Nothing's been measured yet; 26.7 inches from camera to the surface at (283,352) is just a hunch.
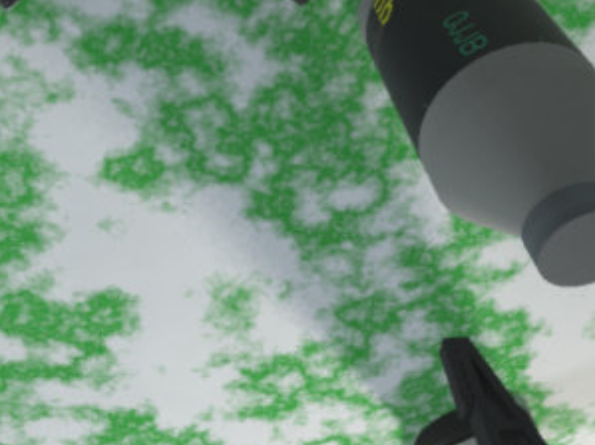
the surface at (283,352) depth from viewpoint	19.4 inches.
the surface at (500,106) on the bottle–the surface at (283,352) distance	10.9 inches.
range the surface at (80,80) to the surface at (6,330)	6.7 inches.
